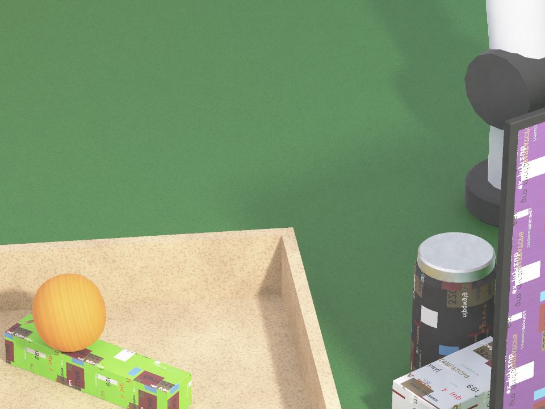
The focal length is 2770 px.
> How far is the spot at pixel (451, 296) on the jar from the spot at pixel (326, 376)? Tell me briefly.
About 0.15 meters.
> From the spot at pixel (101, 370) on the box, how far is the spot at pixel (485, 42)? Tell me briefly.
approx 0.91 meters
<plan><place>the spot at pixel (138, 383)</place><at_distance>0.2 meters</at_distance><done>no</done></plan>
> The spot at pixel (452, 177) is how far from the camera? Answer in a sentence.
I'd estimate 3.13 meters.
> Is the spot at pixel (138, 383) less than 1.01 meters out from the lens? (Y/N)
N
